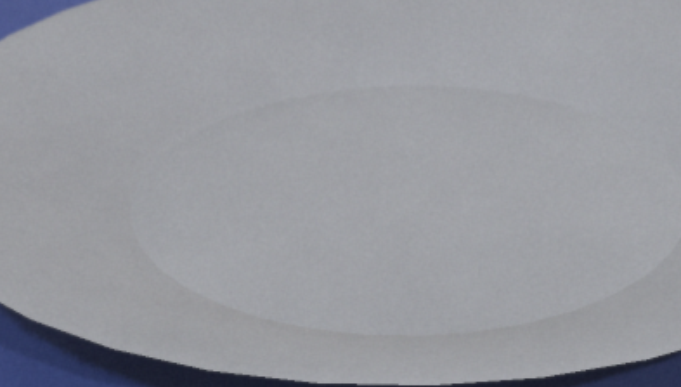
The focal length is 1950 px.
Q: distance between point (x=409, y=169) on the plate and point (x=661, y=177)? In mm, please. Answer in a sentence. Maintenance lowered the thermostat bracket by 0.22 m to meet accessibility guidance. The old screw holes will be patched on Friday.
A string stretched from point (x=409, y=169) on the plate to point (x=661, y=177) would measure 42 millimeters.
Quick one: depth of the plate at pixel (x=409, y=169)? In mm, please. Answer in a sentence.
The plate at pixel (x=409, y=169) sits 331 millimeters from the camera.
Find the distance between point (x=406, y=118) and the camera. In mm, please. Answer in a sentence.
Point (x=406, y=118) has a depth from the camera of 350 millimeters.
